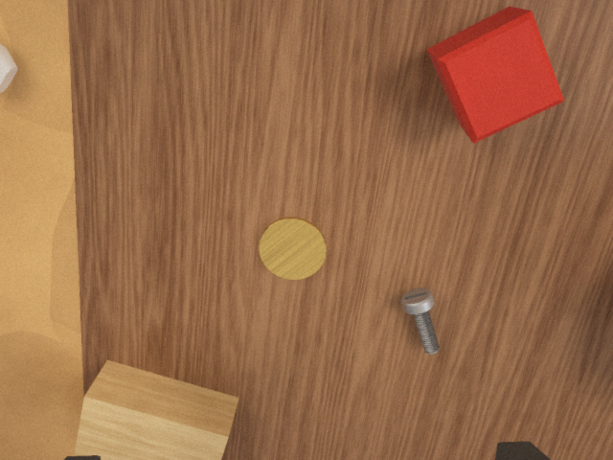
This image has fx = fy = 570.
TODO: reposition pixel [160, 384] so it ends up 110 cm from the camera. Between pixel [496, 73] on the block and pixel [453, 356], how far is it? 11.5 cm.
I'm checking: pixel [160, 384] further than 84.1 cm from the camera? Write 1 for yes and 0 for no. 0
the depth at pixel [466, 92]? 15.8 cm.
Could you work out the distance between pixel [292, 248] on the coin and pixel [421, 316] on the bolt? 5.3 cm.
